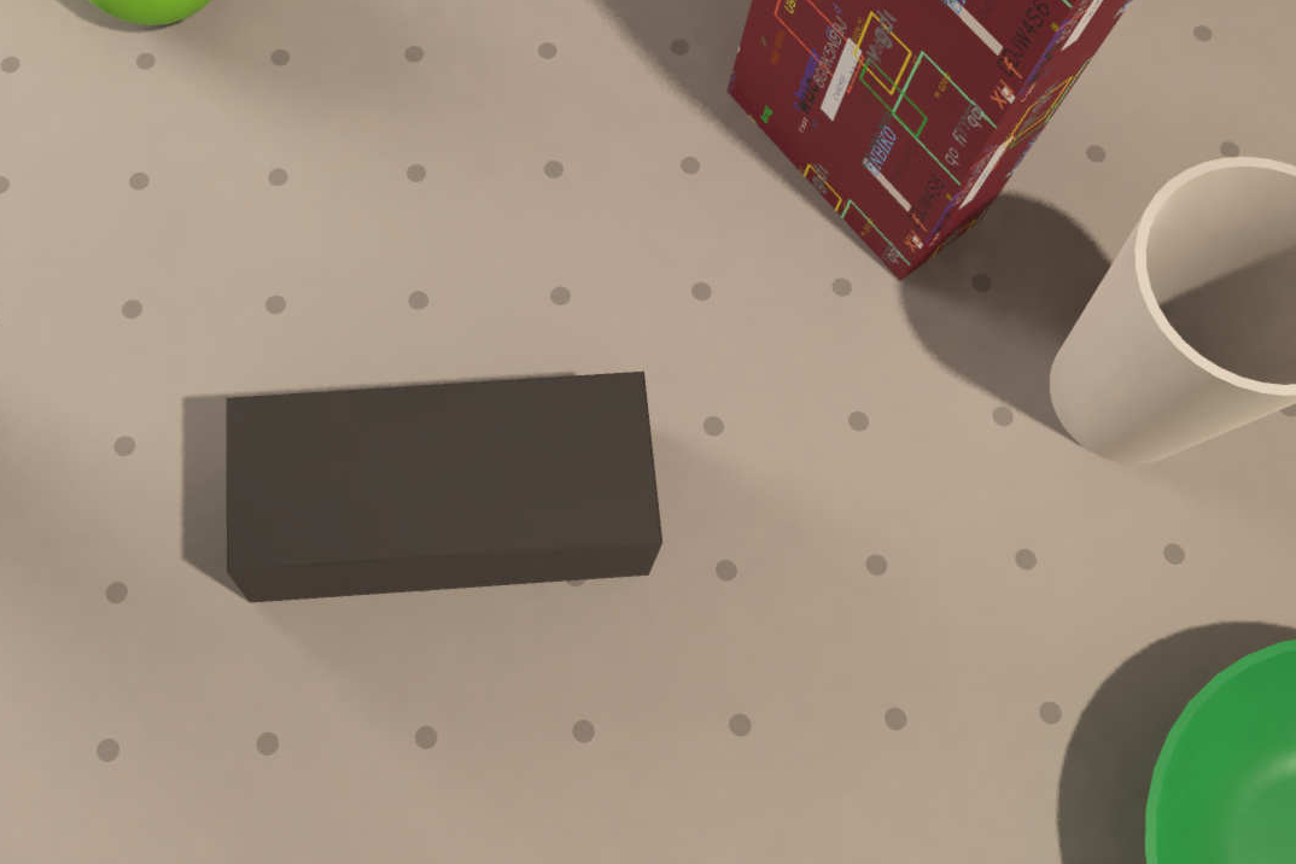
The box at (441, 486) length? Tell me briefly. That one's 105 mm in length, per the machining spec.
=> 105 mm end to end.
